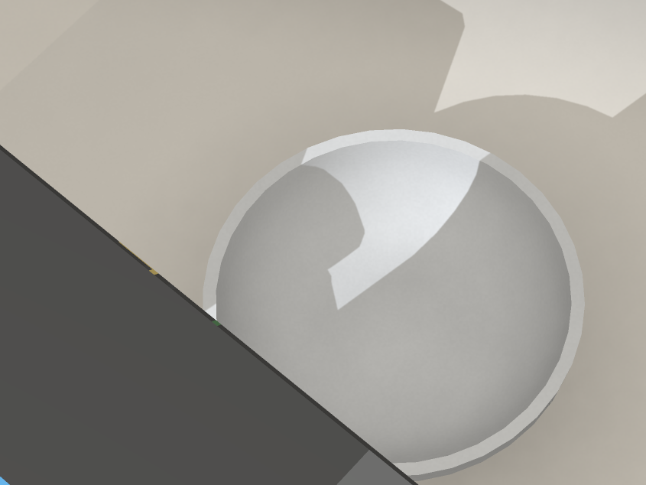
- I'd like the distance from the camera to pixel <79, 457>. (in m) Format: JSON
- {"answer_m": 0.34}
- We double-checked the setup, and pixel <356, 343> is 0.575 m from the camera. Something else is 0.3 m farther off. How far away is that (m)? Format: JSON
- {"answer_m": 0.875}
